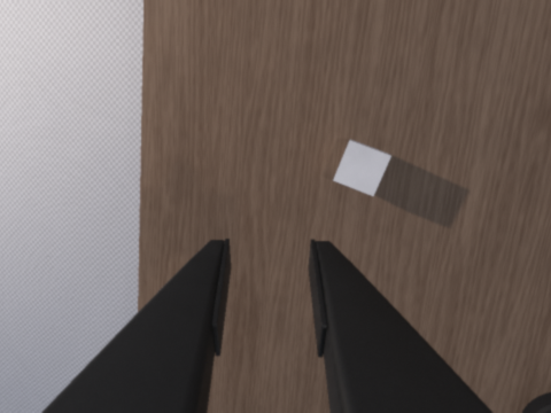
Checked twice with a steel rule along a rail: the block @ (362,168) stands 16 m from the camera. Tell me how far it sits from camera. I think there's been a mix-up: it looks like 15.5 in, not 16 m.
